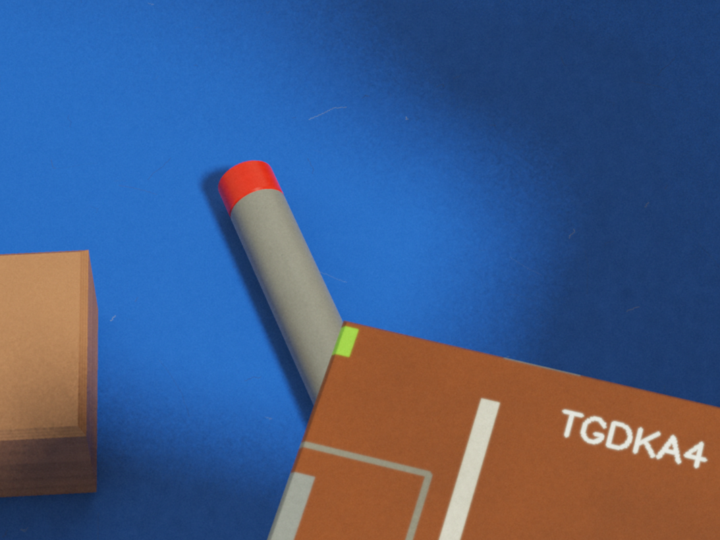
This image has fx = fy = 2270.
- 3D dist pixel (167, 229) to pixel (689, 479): 0.27 m.
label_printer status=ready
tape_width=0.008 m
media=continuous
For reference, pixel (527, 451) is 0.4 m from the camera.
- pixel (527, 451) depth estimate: 0.4 m.
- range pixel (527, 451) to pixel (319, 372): 0.2 m.
